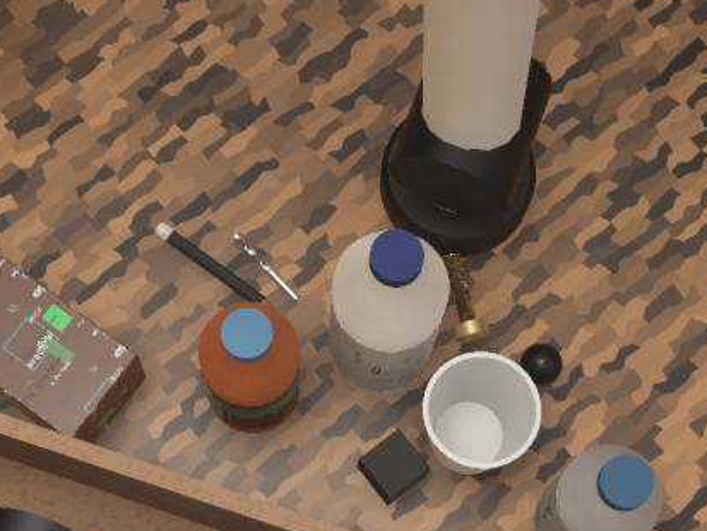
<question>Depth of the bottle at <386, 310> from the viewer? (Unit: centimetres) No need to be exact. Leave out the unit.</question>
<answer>97</answer>
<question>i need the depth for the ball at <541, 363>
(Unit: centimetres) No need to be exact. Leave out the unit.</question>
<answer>111</answer>
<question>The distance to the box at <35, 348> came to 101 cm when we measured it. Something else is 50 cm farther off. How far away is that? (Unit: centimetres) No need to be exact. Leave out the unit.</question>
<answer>151</answer>
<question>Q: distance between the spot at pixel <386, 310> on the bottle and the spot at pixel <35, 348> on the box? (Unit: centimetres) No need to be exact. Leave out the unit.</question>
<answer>23</answer>
